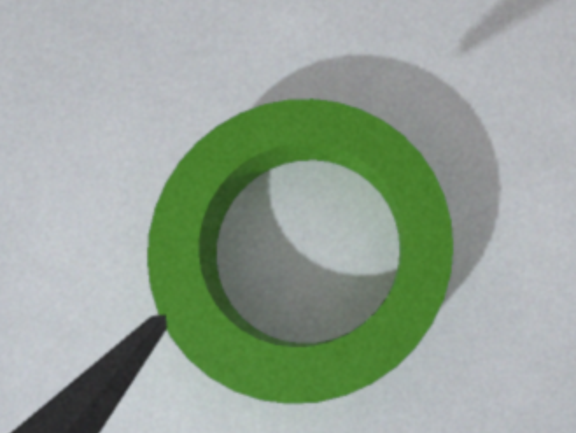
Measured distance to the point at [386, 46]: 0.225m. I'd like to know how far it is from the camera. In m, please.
0.225
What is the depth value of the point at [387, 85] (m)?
0.222
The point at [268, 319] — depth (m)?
0.211
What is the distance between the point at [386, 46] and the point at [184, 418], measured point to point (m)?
0.177
